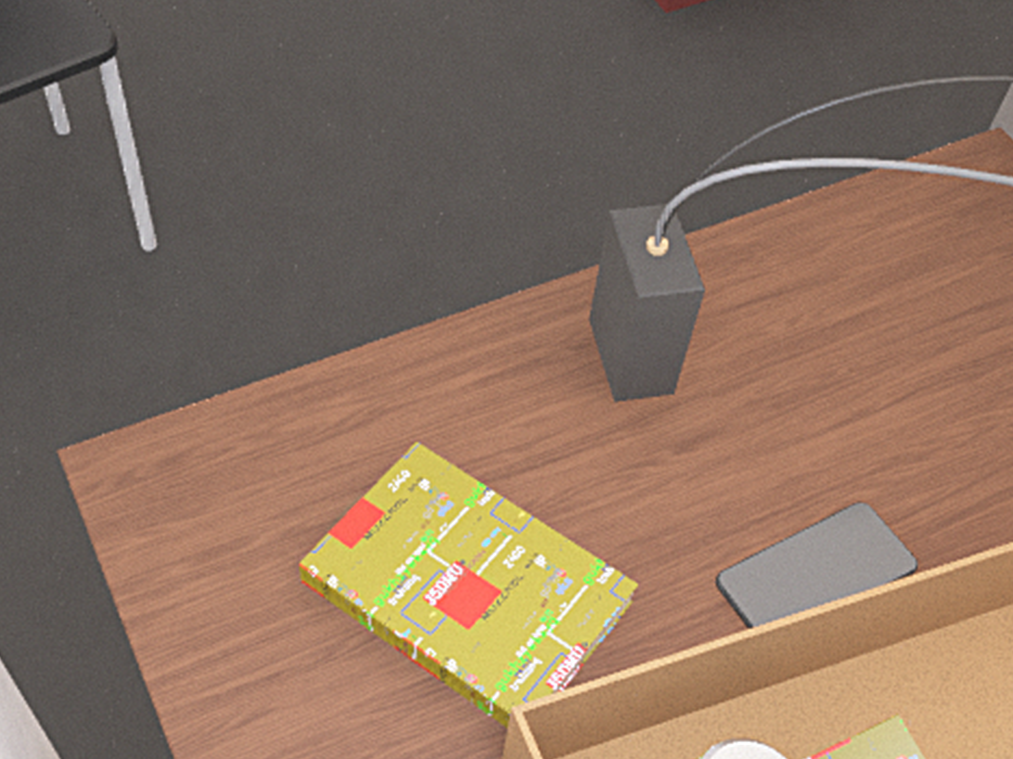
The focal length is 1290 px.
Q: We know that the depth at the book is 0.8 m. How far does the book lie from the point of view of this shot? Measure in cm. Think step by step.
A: Distance ≈ 80.0 cm (from the question)
Answer: 80.0 cm
